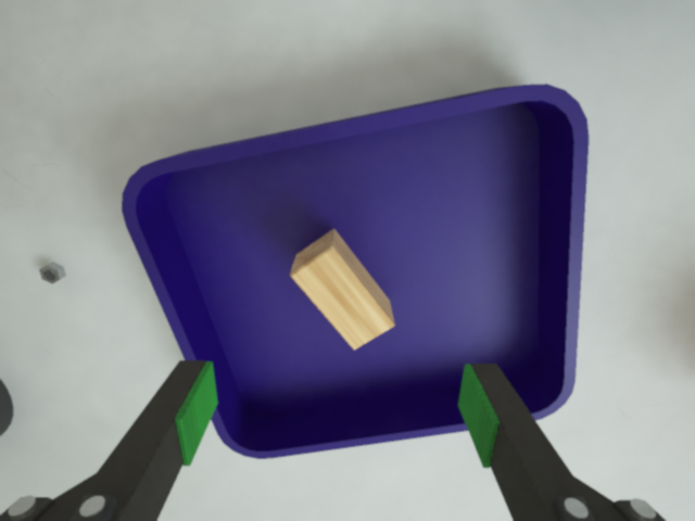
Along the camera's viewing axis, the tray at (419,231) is 192 millimeters out.
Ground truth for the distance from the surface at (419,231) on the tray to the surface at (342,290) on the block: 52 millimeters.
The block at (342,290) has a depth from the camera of 175 millimeters.
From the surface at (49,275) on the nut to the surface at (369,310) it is 175 millimeters.
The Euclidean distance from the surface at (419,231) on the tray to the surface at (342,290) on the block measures 52 millimeters.
